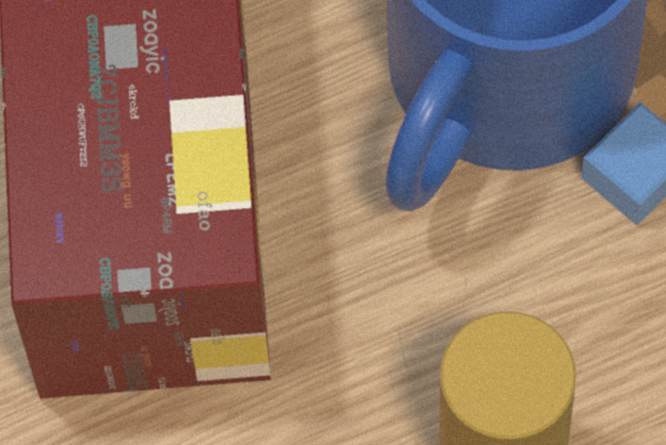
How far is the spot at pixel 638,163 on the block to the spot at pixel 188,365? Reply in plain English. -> The direct distance between the spot at pixel 638,163 on the block and the spot at pixel 188,365 works out to 14.1 centimeters.
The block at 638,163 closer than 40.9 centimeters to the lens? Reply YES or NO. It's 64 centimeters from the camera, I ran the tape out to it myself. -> NO
